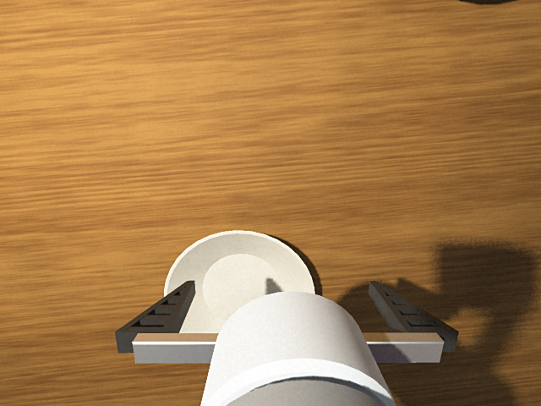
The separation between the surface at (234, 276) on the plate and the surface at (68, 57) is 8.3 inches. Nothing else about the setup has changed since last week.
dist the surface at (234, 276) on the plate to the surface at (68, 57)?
8.3 inches.
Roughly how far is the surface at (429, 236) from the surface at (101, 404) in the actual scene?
14.3 inches.
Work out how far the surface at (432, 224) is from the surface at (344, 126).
4.6 inches.
